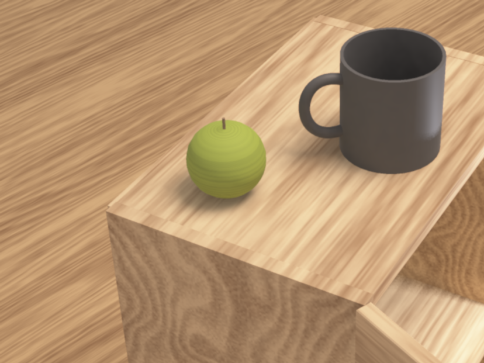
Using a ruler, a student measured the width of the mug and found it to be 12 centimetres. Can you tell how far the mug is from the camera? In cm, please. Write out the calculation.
Physical size = 12.0 cm (as stated)
Edge pixels: (301, 94), (442, 104)
Size in the image = √((442 - 301)² + (104 - 94)²) = 141 px
Focal length ≈ 1180 px
Depth = focal length × physical size / size in the image = 1180 × 12.0 / 141 = 100.4 cm
